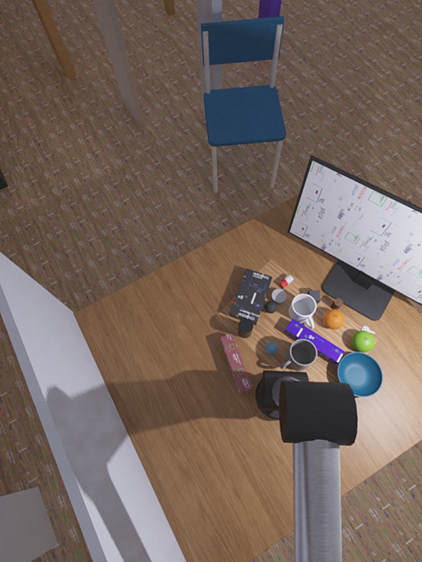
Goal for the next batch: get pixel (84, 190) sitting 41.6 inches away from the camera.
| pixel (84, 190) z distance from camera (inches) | 99.8 |
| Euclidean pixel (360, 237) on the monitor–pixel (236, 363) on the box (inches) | 21.2 |
